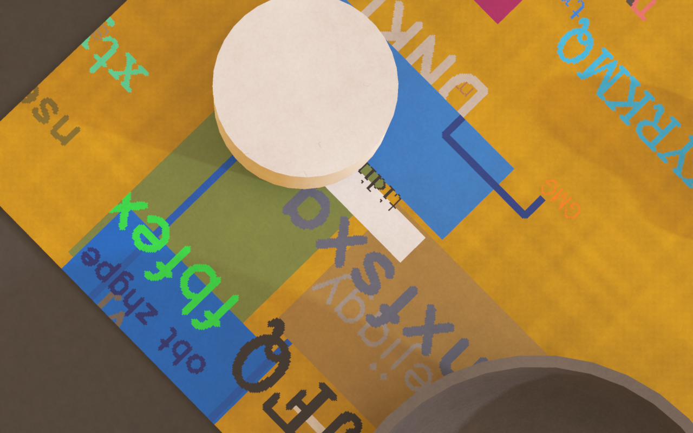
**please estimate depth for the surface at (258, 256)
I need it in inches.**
26 inches

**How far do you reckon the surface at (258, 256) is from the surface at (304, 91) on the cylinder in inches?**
2 inches

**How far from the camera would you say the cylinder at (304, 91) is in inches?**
25.1 inches

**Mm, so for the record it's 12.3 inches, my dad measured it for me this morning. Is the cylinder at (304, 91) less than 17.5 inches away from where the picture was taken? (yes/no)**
yes

